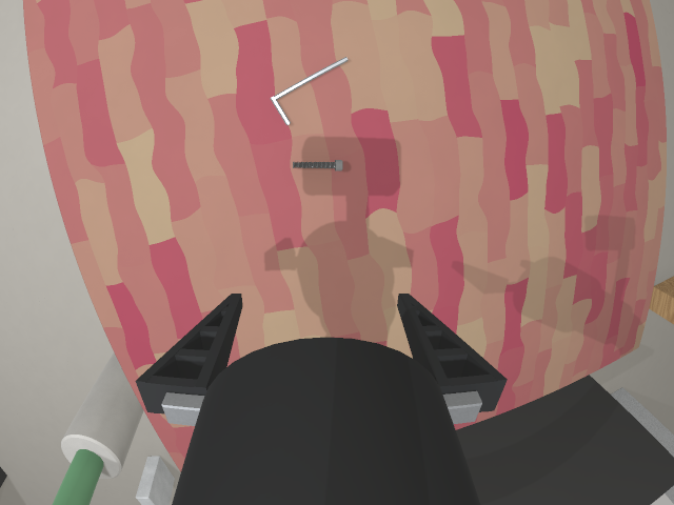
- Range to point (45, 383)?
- around 1.047 m
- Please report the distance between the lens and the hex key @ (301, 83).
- around 0.283 m
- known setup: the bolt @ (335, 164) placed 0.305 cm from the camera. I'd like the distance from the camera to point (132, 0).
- around 0.234 m
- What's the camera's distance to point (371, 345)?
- around 0.077 m
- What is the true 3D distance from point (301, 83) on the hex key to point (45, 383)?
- around 1.465 m
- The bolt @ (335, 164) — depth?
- That 0.305 cm doesn't fit this picture. I'd estimate 0.305 m.
